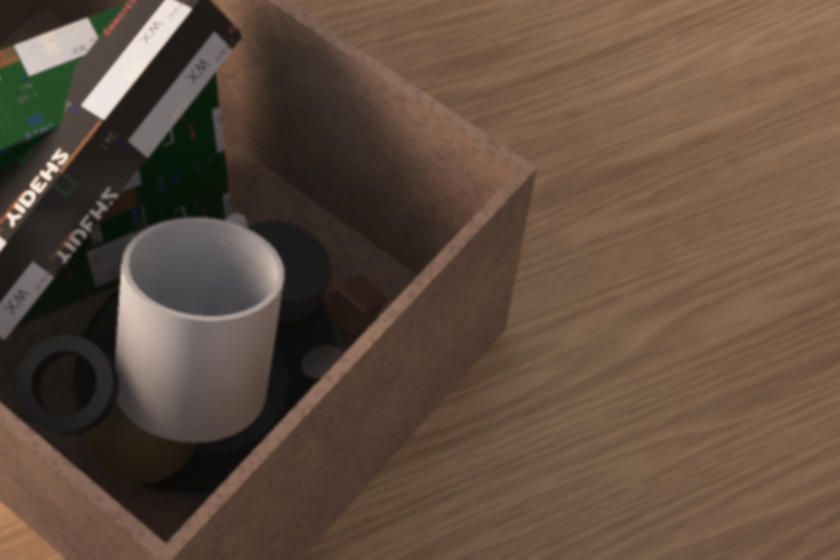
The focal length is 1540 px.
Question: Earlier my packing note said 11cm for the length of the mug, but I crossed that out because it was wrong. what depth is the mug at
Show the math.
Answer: Real span: about 11.0 cm
Opposite edges: (190, 440), (206, 219)
Span in pixels = sqrt((206 - 190)^2 + (440 - 219)^2) = 222 px
Depth = focal length * real span / span in pixels = 1540 * 11.0 / 222 = 76.3 cm
